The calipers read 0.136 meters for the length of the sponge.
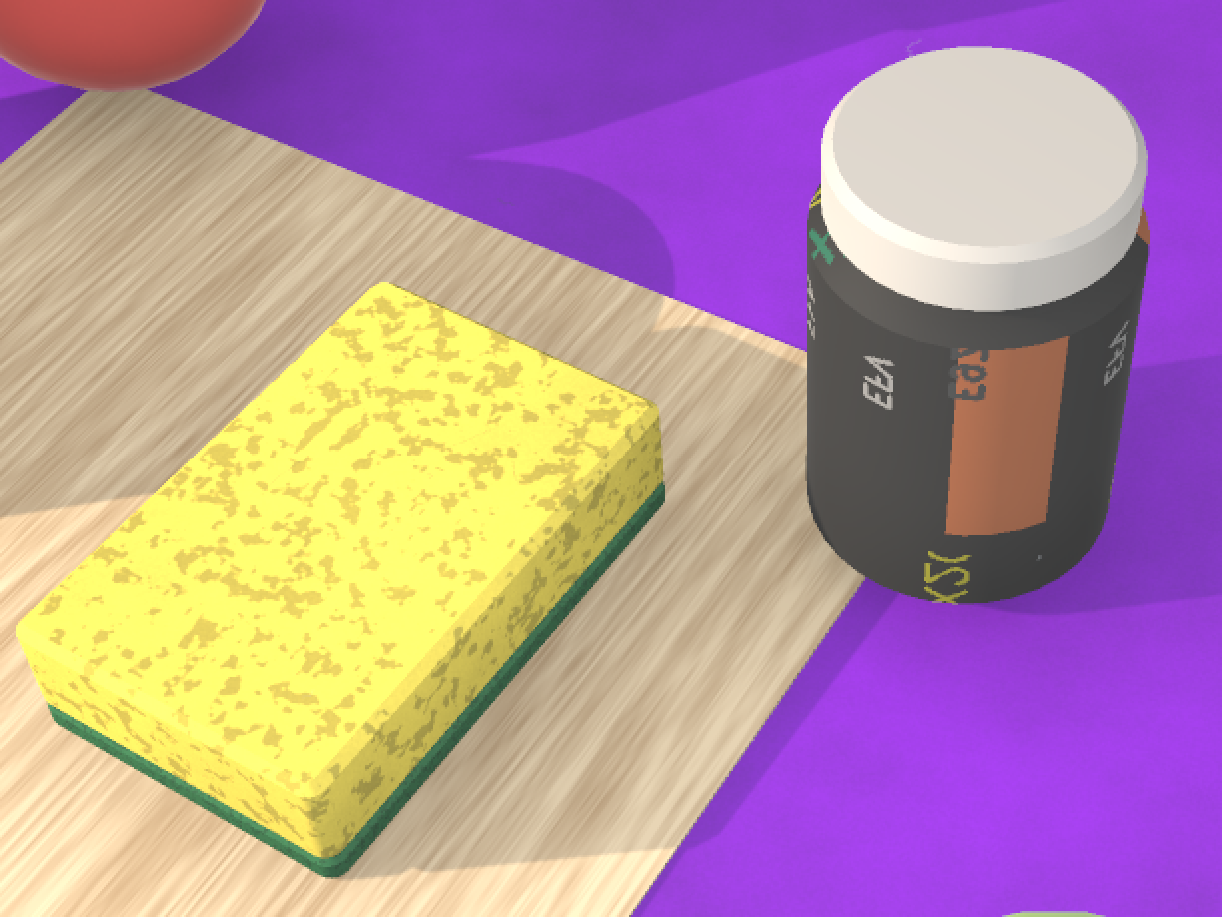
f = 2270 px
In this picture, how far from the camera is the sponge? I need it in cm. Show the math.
True span ~ 13.6 cm (from the question)
Edges: (155, 780), (528, 346)
Apparent span = sqrt((528 - 155)**2 + (780 - 346)**2) = 572 px
Depth = focal length * true span / apparent span = 2270 * 13.6 / 572 = 54.0 cm
